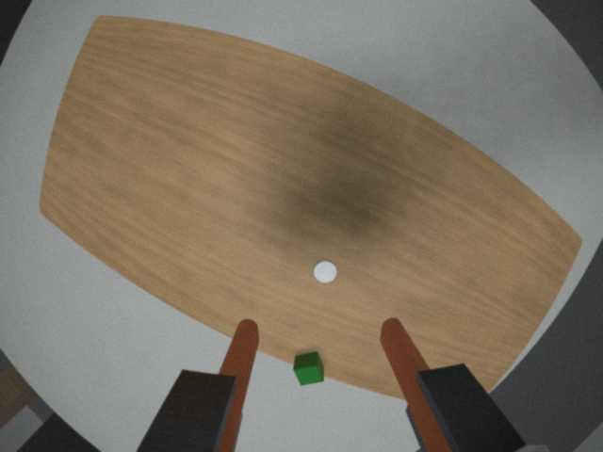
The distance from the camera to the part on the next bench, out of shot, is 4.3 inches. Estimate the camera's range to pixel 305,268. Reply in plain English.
Roughly 9.8 inches from the viewpoint.
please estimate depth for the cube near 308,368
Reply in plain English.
Depth: 9.5 inches.
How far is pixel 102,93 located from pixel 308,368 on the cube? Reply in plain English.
14.6 inches or so.
